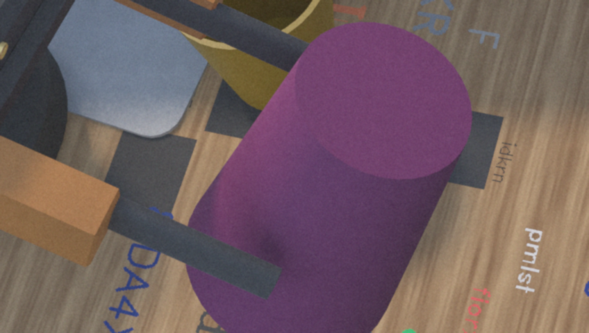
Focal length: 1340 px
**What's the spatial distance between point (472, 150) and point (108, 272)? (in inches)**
7.7 inches

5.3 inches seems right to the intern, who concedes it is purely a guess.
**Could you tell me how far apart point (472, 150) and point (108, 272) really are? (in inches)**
7.7 inches

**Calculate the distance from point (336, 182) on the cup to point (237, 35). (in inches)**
3.2 inches

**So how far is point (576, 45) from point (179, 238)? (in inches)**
14.8 inches

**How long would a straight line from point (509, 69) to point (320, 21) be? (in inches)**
4.5 inches

